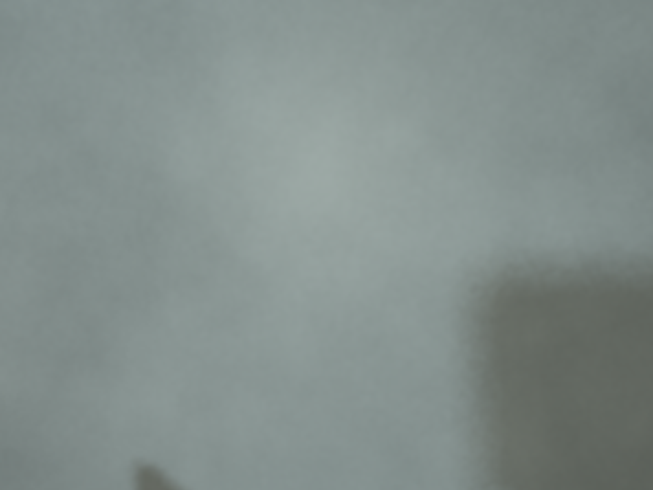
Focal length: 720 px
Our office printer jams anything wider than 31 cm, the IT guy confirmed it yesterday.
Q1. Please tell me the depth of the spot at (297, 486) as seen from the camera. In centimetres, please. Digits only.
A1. 13.9

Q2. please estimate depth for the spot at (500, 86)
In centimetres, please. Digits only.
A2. 12

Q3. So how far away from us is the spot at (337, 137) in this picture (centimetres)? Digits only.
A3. 12.2

